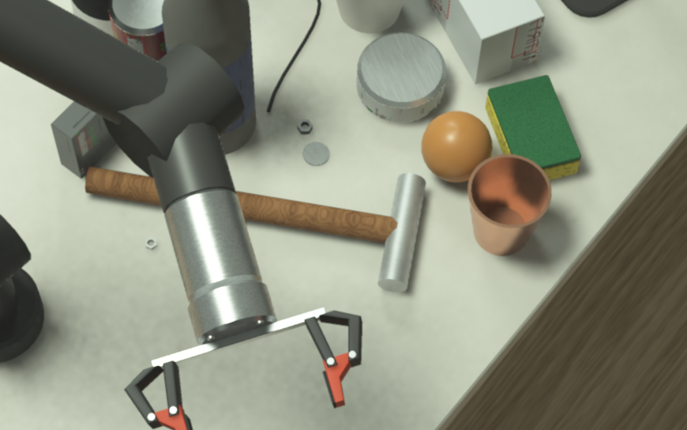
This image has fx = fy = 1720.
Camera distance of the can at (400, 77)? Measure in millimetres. Approximately 1631mm
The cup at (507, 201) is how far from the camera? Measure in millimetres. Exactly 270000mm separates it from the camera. 270000mm can't be right. It looks like about 1596mm.
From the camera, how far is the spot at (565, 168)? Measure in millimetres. Approximately 1608mm
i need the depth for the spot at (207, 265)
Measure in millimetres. Approximately 1146mm
